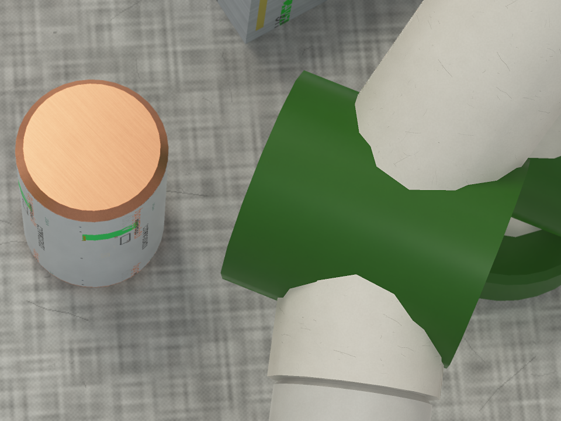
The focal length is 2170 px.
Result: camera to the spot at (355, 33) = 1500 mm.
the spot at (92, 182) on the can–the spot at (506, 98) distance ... 341 mm
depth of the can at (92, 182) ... 1302 mm
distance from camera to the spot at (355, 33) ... 1500 mm
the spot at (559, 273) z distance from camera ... 1408 mm
